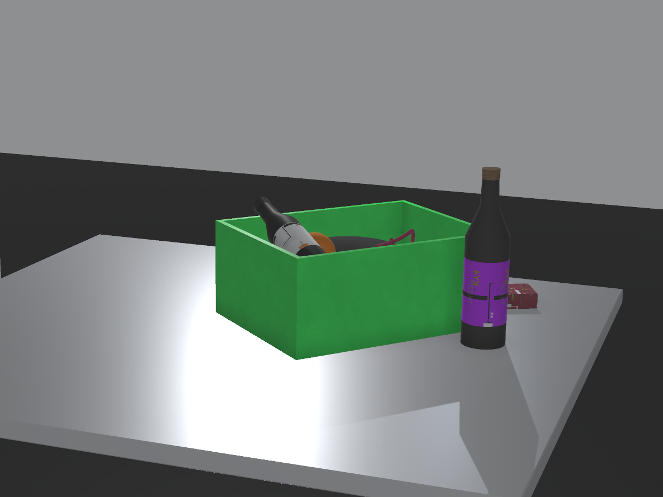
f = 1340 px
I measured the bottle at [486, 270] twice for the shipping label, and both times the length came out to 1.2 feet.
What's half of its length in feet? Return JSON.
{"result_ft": 0.6}
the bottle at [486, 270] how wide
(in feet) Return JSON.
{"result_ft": 0.3}
